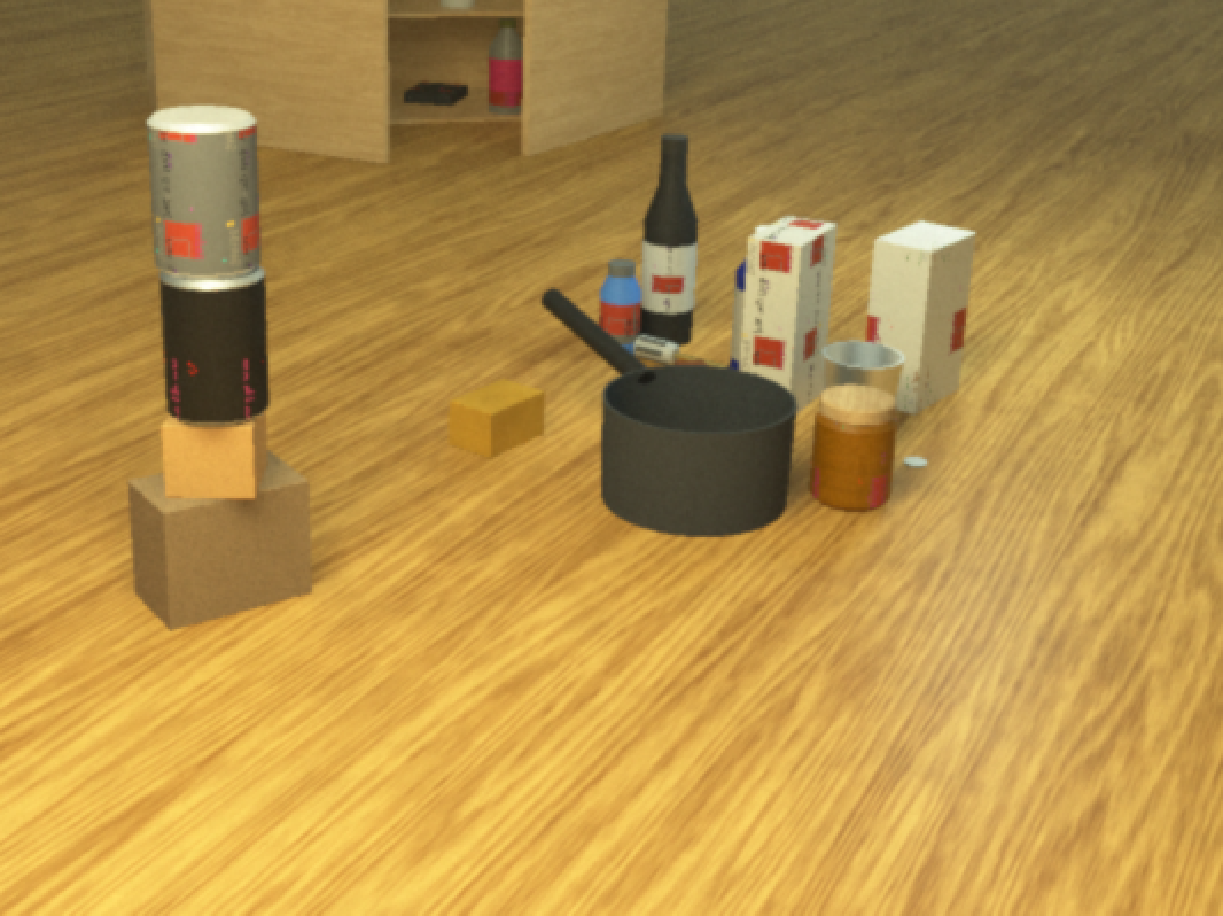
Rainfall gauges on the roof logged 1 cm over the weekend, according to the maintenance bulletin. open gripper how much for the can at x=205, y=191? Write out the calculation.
Depth: about 119.1 cm
Opposite edges: (152, 194), (258, 190)
Size in the image = sqrt((258 - 152)^2 + (194 - 190)^2) = 106 px
Focal length: about 1720 px
Physical size = depth * size in the image / focal length = 119.1 * 106 / 1720 = 7.3 cm
